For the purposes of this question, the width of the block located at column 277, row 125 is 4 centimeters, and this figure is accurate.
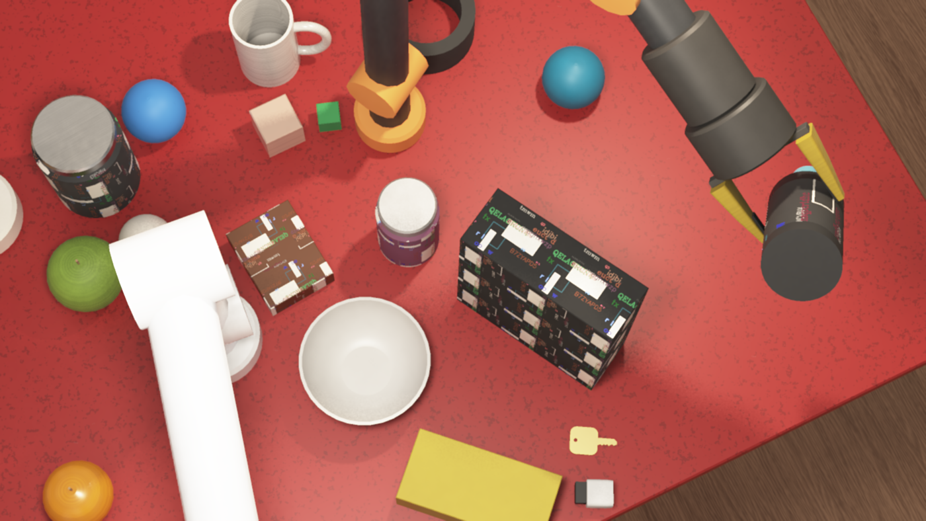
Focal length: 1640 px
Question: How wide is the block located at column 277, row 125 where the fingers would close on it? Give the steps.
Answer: True size ≈ 4.0 cm, as given
No estimate is needed, so the answer is 4.0 cm.
